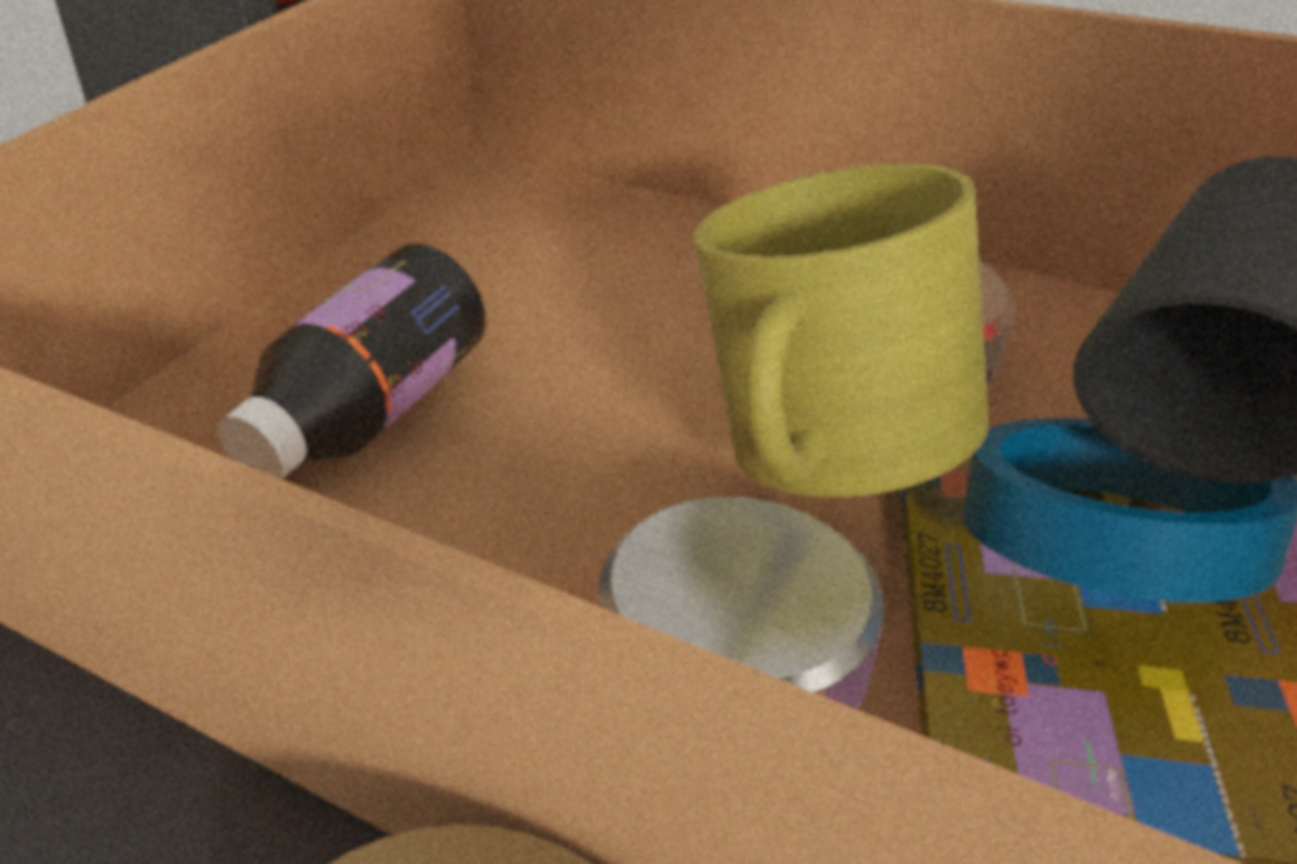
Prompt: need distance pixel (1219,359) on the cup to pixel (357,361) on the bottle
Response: Close to 0.291 m.

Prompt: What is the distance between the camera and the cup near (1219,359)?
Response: I'd say 0.364 m.

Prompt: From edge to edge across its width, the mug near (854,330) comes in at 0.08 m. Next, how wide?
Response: 0.08 m

